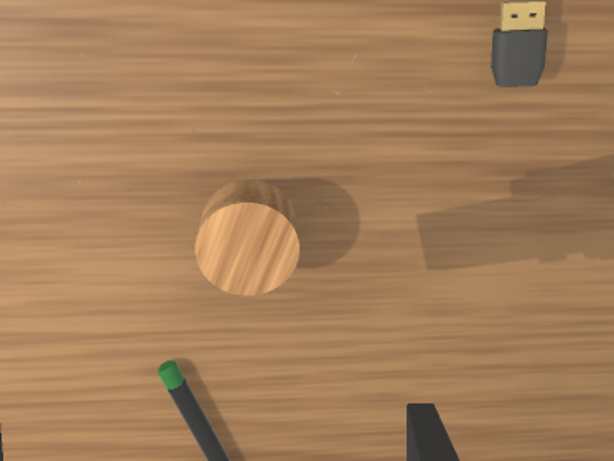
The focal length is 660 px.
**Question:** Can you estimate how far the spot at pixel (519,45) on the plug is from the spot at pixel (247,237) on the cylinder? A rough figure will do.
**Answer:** About 11 cm apart.

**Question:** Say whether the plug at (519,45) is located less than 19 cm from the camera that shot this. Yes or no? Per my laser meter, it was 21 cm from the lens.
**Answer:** No

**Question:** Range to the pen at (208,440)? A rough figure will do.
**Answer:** The depth is 27 cm.

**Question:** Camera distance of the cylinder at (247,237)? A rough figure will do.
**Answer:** That's 22 cm.

